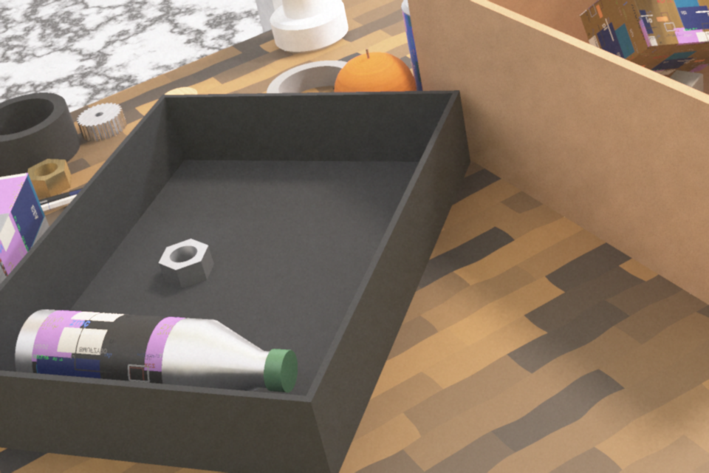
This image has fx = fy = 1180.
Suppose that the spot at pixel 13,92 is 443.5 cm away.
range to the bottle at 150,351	114.4 cm.
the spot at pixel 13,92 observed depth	443.5 cm.
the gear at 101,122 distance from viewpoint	171 cm.
